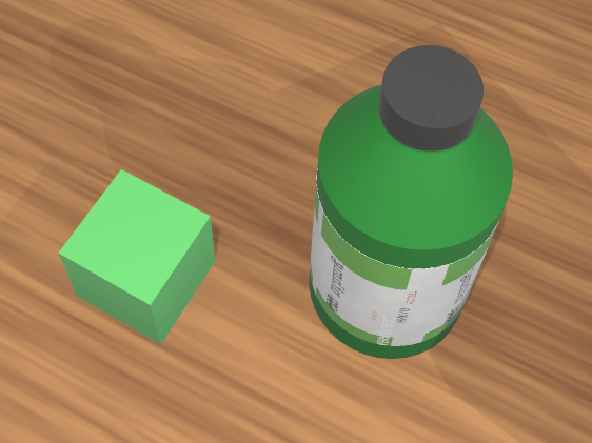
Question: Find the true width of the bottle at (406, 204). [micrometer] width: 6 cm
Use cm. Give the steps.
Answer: Real size ≈ 6.0 cm (from the question)
There's nothing to calculate: the width is 6.0 cm.
